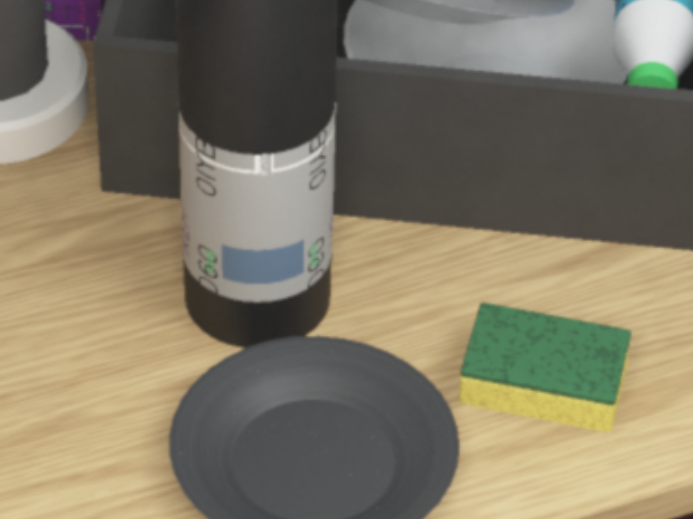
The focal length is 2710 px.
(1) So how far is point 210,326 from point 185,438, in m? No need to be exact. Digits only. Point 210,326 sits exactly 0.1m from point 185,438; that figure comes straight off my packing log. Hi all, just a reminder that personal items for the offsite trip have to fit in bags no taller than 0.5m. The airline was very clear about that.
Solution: 0.1
